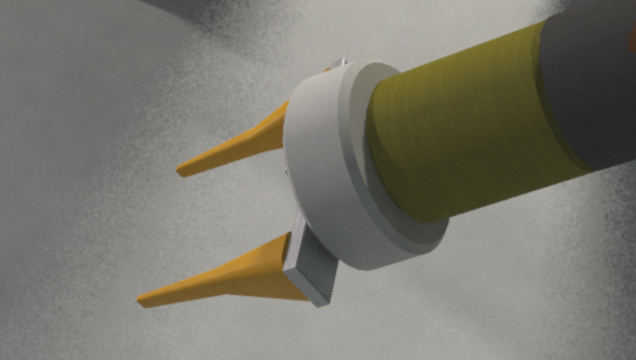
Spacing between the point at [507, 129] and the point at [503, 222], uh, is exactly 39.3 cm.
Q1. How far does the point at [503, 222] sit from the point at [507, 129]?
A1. 39.3 cm

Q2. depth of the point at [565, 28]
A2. 67.9 cm

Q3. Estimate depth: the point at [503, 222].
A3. 107.4 cm

